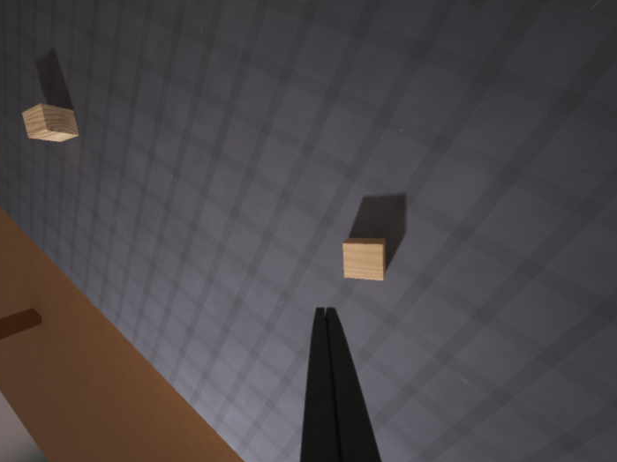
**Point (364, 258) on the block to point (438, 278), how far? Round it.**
about 5 cm

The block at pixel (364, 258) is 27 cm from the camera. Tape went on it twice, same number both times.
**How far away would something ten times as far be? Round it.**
270 cm

